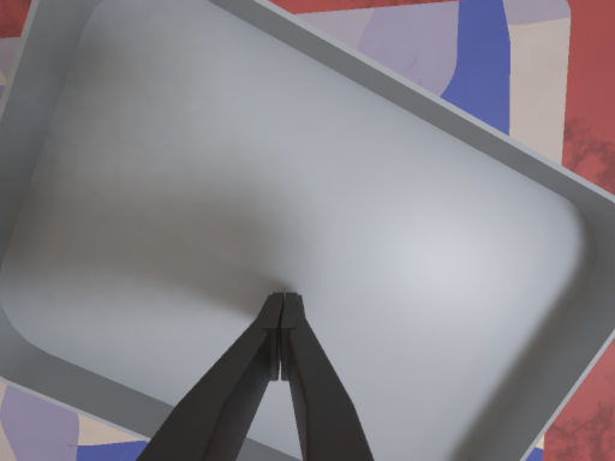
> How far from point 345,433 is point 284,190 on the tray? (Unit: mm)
Around 106 mm
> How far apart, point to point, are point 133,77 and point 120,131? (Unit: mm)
Around 26 mm
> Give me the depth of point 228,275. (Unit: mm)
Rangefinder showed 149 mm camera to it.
149 mm
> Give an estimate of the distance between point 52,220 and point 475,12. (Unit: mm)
Around 233 mm
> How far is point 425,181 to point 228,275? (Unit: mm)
Around 113 mm
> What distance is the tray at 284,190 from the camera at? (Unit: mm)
Around 142 mm
